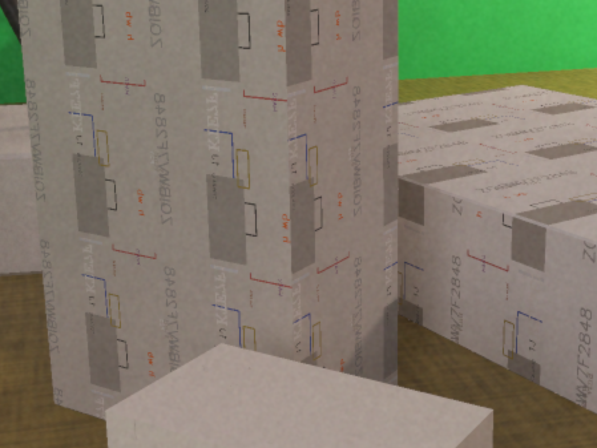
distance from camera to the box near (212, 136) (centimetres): 30.4
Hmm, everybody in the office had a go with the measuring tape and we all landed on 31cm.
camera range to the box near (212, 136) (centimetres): 31
